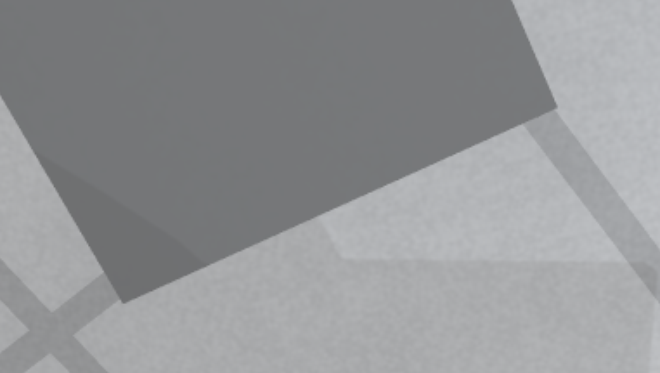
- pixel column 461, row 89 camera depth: 79 mm
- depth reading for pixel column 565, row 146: 115 mm
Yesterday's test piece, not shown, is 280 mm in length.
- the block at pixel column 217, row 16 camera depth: 78 mm
